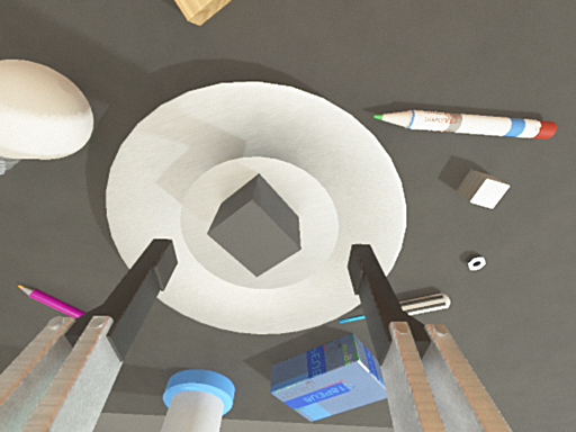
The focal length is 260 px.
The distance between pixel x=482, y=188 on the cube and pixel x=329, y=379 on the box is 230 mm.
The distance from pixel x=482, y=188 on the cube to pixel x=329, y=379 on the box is 230 mm.
